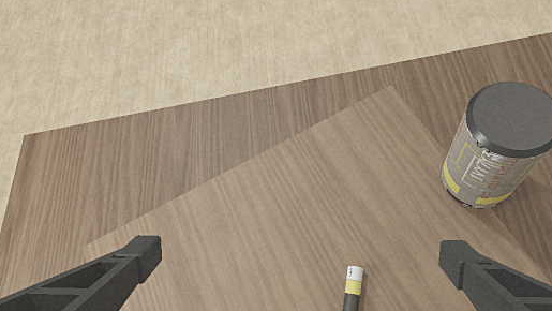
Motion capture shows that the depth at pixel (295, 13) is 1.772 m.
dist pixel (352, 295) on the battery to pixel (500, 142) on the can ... 0.228 m.
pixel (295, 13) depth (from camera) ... 1.772 m.
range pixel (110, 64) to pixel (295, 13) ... 0.906 m.
